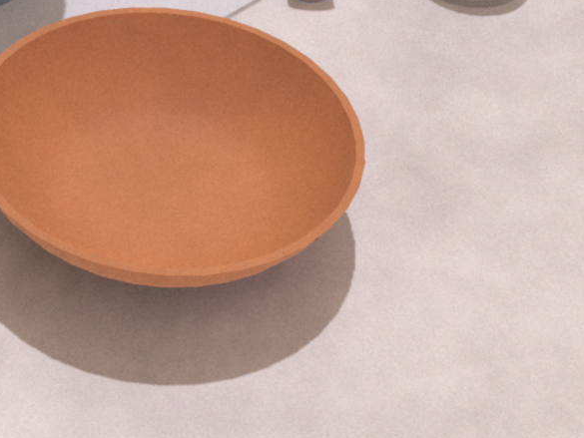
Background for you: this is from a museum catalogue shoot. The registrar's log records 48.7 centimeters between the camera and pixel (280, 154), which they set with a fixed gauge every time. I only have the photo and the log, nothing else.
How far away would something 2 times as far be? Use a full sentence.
Going by the figure you gave, it's 97.4 centimeters.

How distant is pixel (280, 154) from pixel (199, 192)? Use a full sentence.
Pixel (199, 192) and pixel (280, 154) are 2.6 centimeters apart.

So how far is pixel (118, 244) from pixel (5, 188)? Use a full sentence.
The vector from pixel (118, 244) to pixel (5, 188) has a length of 3.4 centimeters.

